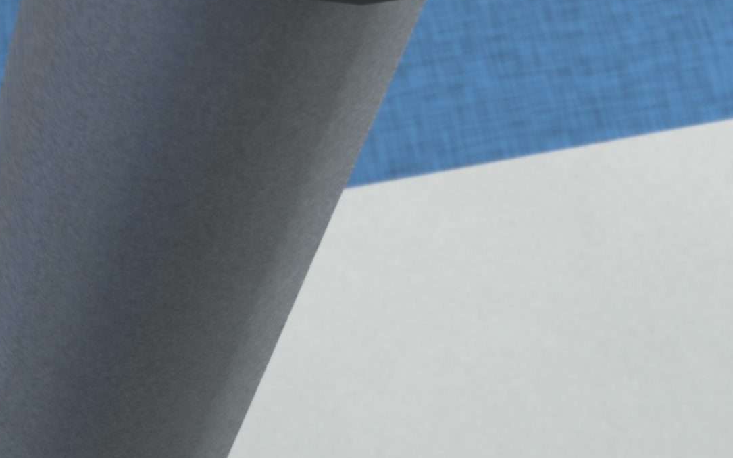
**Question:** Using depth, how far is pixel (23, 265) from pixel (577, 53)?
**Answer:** 159 centimetres

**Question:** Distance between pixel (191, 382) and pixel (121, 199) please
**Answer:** 7 centimetres

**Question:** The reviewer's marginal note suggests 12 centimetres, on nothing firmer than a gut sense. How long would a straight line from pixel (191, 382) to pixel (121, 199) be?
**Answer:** 7 centimetres

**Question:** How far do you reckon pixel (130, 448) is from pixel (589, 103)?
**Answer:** 153 centimetres

